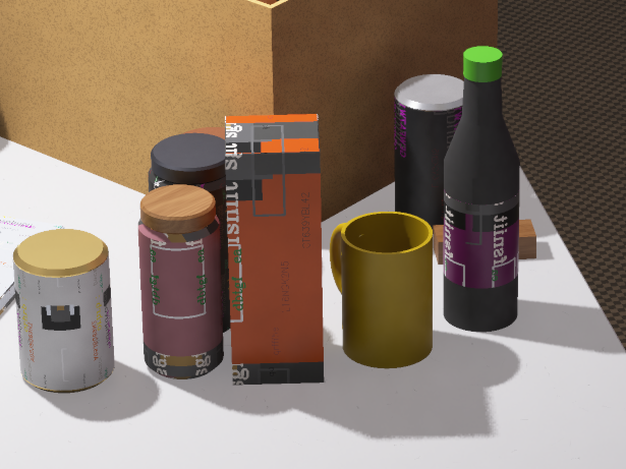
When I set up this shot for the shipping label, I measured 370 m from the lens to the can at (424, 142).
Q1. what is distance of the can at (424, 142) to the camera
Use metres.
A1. About 2.67 m, going by the photo. Is 370 m a typo?

